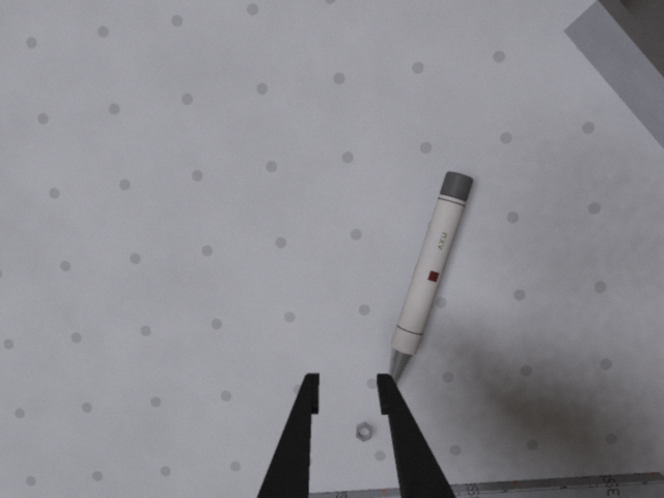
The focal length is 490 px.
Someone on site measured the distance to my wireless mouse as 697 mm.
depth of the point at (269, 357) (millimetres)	305
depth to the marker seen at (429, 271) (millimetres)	277
